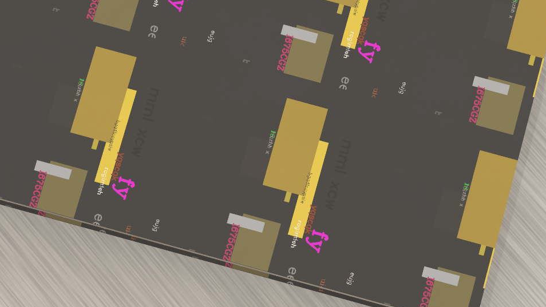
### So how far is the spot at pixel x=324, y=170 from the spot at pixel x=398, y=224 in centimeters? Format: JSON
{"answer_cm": 3.1}

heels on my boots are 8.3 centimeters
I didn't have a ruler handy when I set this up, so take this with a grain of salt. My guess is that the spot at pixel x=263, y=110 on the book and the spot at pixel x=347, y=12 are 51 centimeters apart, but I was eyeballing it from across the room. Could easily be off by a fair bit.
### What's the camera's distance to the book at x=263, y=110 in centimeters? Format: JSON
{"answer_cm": 60.1}

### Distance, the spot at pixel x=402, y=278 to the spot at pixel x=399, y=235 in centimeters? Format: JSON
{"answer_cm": 1.5}

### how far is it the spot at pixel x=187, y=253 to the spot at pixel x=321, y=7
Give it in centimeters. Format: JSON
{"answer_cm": 9.8}

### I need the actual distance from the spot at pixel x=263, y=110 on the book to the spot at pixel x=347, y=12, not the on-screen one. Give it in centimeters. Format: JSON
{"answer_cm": 4.5}

